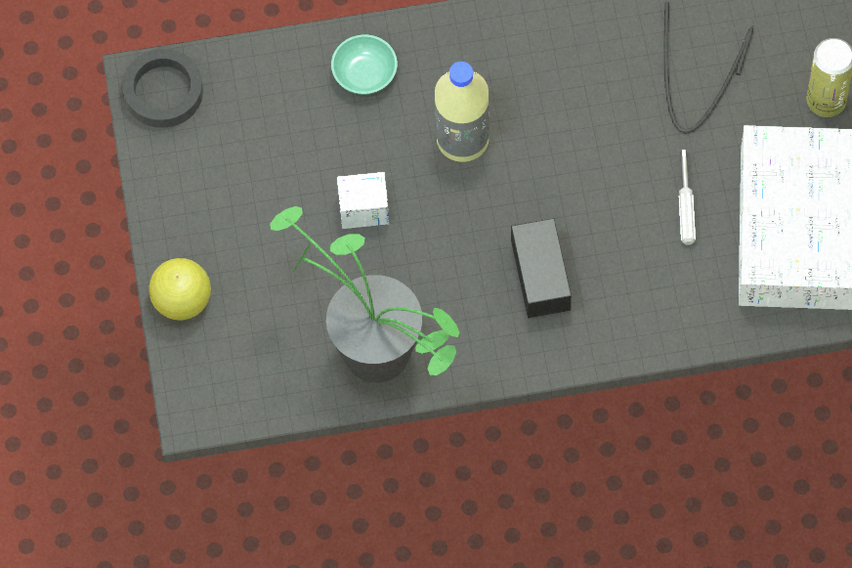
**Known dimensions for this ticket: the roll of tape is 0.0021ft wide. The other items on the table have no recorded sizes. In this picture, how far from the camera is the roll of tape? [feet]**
16.1ft

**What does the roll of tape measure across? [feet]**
About 0.3ft, going by the photo. Is 0.0021ft a typo?

